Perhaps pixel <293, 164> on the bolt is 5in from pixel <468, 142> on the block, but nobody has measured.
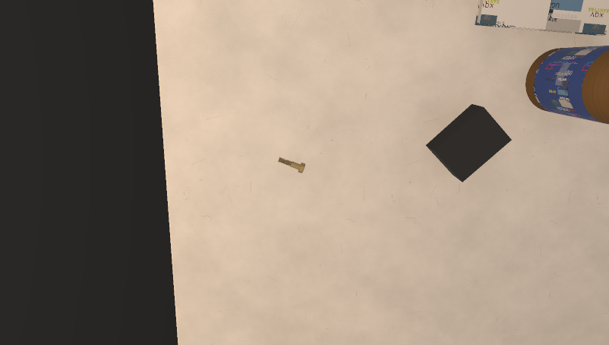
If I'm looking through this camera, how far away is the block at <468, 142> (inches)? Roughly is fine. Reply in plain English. Along the camera's viewing axis, the block at <468, 142> is 16in out.
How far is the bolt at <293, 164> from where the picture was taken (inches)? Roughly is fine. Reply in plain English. The camera depth at the bolt at <293, 164> is 17in.
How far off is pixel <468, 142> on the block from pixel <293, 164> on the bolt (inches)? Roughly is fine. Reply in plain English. A string stretched from pixel <293, 164> on the bolt to pixel <468, 142> on the block would measure 7in.
